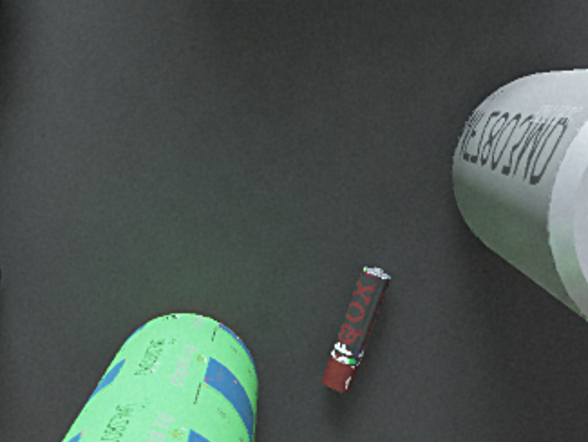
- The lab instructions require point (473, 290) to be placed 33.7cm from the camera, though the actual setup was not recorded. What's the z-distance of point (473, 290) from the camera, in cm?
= 32.4
